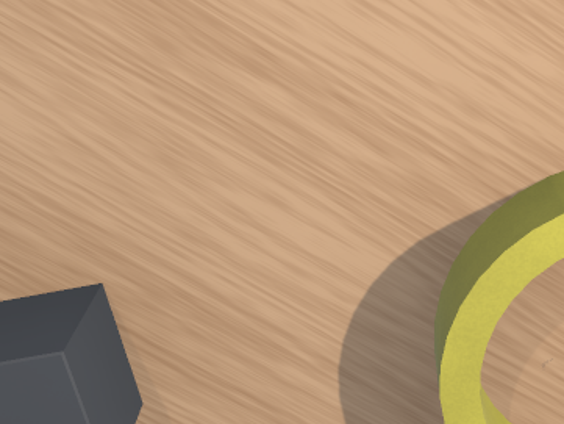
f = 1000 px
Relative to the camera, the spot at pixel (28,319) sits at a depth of 24.7 cm.
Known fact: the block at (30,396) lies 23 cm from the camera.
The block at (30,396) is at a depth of 23 cm.
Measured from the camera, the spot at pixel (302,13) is 23 cm away.
